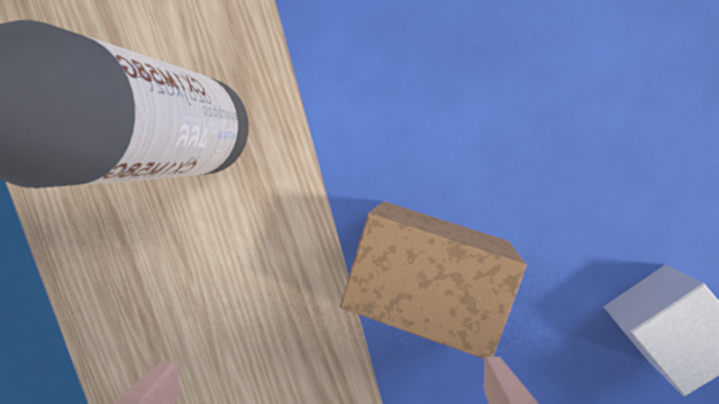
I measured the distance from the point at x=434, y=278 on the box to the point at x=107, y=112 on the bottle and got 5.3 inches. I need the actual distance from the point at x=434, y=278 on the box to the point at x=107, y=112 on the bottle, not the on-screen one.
5.3 inches
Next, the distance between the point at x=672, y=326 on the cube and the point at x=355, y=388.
Around 6.3 inches
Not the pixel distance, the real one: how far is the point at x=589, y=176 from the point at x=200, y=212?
Around 8.3 inches
